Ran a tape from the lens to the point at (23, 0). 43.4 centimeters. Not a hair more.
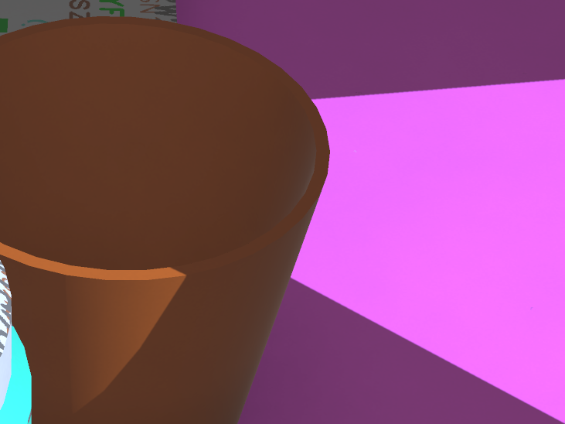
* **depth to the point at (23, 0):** 43.4 centimeters
